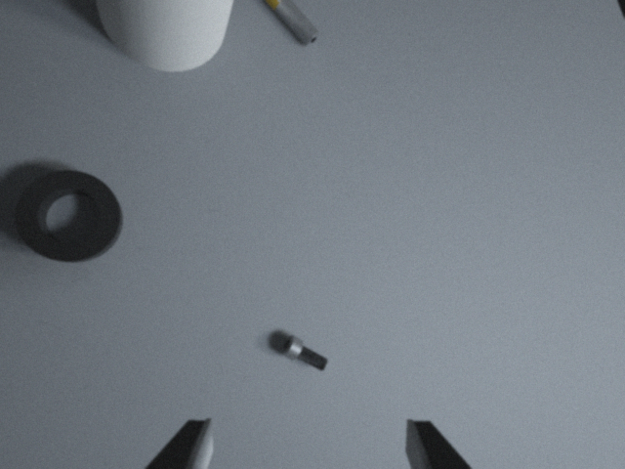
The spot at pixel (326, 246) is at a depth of 12.4 inches.
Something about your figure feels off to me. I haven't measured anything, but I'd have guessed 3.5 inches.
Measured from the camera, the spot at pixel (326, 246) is 12.4 inches away.
